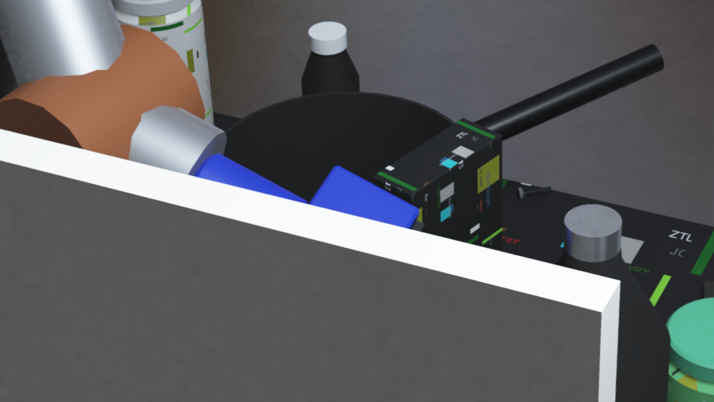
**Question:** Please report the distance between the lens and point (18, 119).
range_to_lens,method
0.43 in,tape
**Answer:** I think there's been a mix-up: it looks like 43.2 in, not 0.43 in.

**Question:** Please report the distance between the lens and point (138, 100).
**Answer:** 43.7 in

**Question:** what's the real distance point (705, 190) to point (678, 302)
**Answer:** 67.2 in

